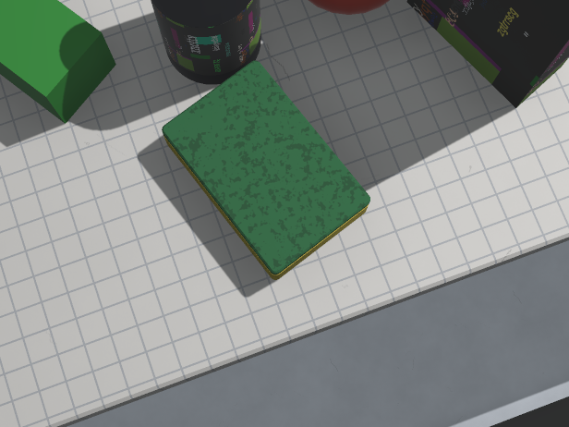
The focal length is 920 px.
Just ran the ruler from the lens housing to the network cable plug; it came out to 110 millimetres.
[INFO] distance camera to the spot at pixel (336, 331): 1429 millimetres
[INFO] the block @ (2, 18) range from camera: 494 millimetres
